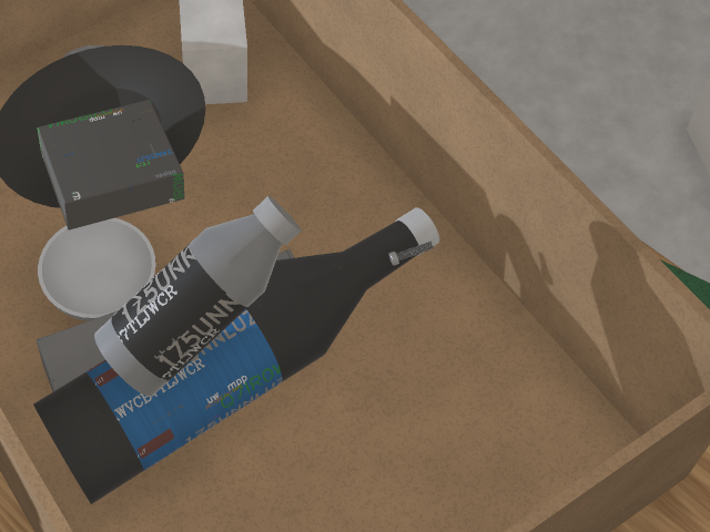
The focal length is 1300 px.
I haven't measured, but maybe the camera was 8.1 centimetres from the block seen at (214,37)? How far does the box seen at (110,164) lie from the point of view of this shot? Looks like 89.6 centimetres.
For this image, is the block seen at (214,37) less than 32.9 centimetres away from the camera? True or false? False
